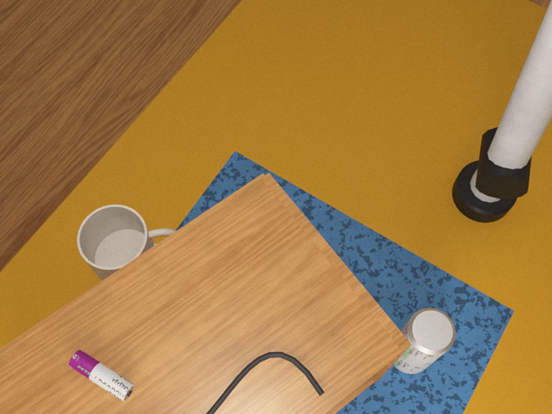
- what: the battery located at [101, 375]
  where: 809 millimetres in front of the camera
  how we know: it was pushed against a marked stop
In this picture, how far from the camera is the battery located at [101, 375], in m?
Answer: 0.809 metres.
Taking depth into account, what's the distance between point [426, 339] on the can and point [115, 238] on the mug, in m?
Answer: 0.567 metres.
